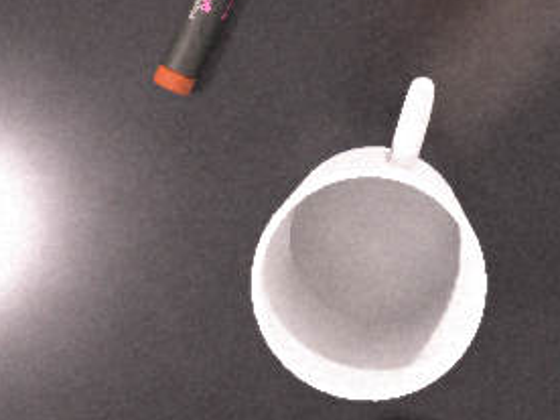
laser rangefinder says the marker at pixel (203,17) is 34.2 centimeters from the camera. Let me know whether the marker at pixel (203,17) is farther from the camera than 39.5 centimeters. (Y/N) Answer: N
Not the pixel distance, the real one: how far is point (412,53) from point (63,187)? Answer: 13.1 centimeters
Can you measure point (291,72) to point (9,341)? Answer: 13.8 centimeters
